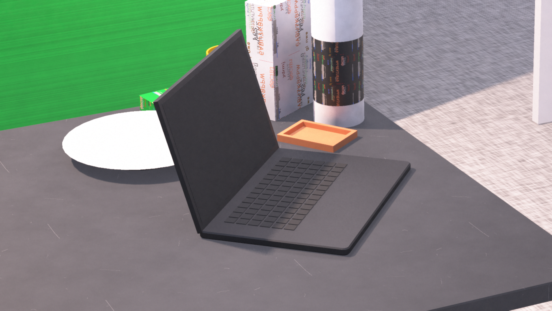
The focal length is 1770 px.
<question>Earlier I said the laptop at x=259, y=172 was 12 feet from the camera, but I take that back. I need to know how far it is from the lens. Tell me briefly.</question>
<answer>The camera sees the laptop at x=259, y=172 at a depth of 9.3 feet.</answer>
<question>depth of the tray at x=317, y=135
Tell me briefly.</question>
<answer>The camera is separated from the tray at x=317, y=135 by 9.8 feet.</answer>
